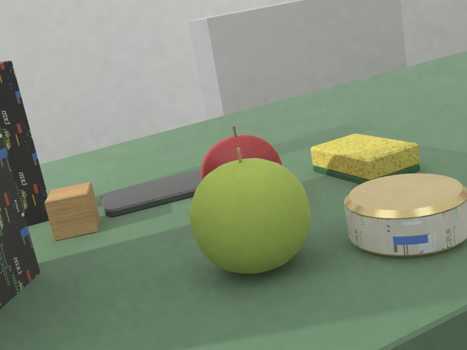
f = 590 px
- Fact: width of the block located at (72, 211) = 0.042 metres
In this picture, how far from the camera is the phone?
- The camera is 0.577 metres from the phone.
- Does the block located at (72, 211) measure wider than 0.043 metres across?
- No.
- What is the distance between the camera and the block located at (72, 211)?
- Depth: 0.51 metres.
